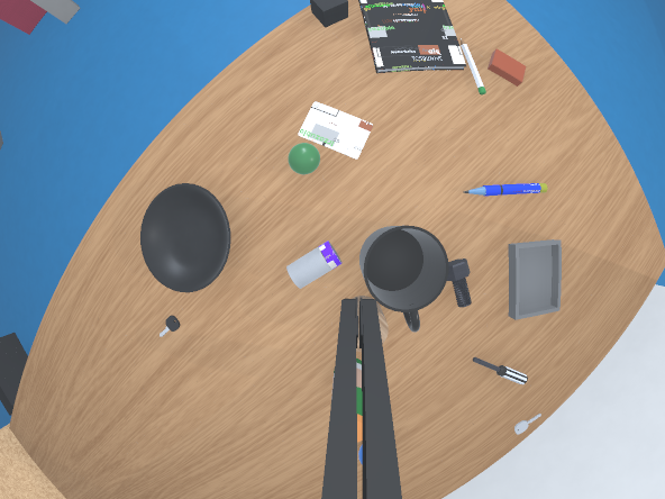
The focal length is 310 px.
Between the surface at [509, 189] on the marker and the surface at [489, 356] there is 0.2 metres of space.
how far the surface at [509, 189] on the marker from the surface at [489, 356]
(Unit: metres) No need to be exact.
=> 0.2
